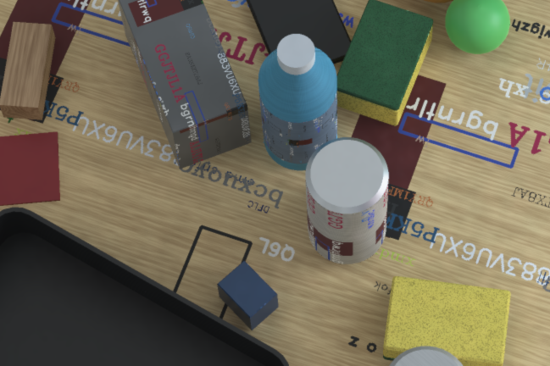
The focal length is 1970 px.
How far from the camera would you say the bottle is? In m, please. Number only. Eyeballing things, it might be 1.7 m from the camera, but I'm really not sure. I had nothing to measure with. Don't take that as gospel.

1.58

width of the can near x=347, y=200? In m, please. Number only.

0.06

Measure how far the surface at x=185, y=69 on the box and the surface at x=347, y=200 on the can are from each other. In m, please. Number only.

0.2

